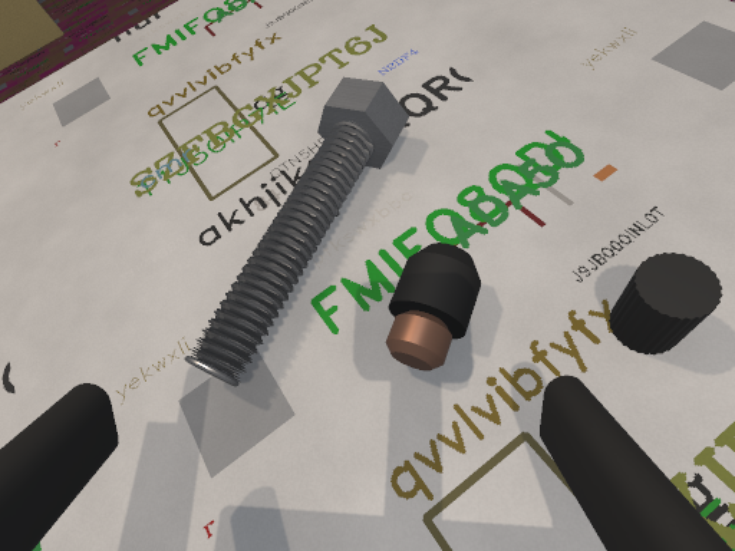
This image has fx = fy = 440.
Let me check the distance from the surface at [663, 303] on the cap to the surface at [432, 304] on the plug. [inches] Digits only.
2.3

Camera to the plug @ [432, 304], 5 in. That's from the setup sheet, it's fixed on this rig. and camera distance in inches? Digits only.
5

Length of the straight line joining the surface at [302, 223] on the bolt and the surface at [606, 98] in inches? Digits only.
5.5

